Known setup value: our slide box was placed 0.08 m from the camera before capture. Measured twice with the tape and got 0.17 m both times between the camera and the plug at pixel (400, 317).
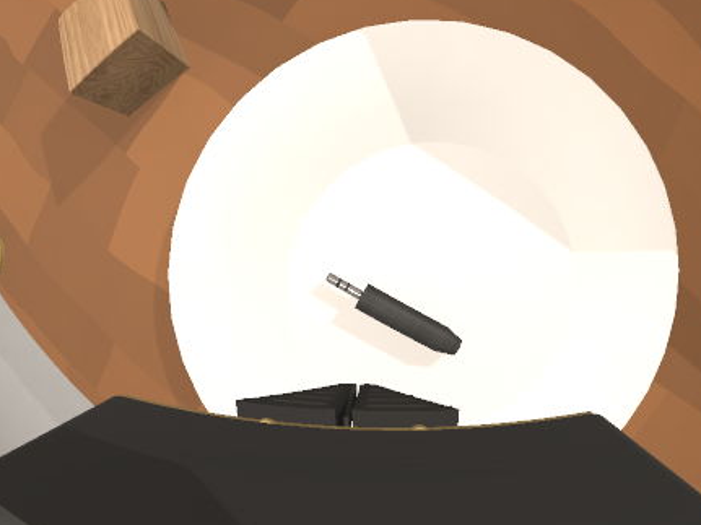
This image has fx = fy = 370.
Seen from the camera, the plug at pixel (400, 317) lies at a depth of 0.17 m.
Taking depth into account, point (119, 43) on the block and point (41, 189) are 0.151 m apart.
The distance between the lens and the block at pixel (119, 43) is 0.136 m.
